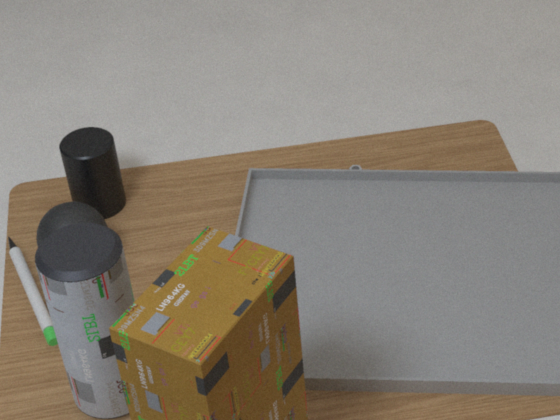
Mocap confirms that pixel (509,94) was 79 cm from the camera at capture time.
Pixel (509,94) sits 79 cm from the camera.
